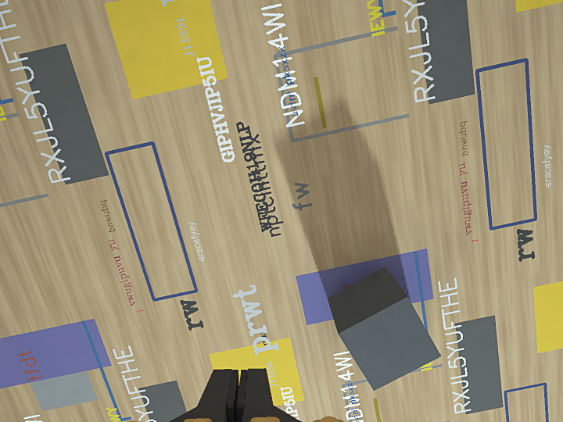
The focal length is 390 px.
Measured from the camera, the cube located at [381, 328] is 173 mm away.
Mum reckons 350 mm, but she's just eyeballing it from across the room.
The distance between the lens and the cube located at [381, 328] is 173 mm.
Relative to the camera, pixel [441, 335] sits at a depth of 214 mm.
